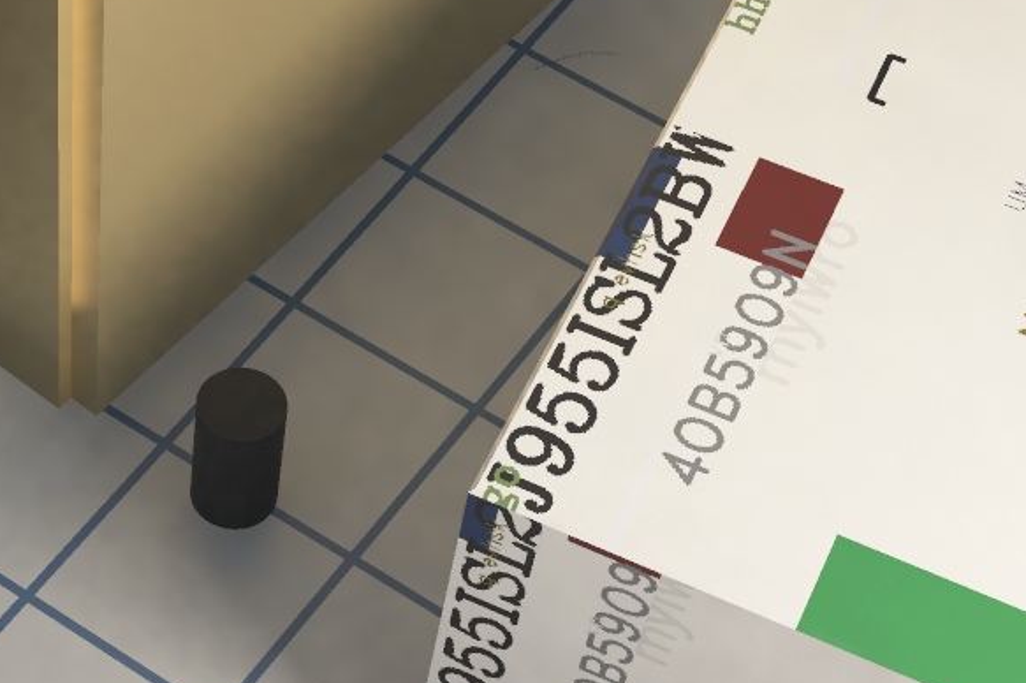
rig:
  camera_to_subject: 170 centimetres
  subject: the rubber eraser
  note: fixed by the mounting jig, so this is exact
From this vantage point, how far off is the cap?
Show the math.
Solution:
Physical size ≈ 1.6 cm
Endpoints: (194, 445), (282, 451)
Size in pixels = √((282 - 194)² + (451 - 445)²) = 88 px
Focal length ≈ 2760 px
Depth = focal length · physical size / size in pixels = 2760 · 1.6 / 88 = 50.2 cm
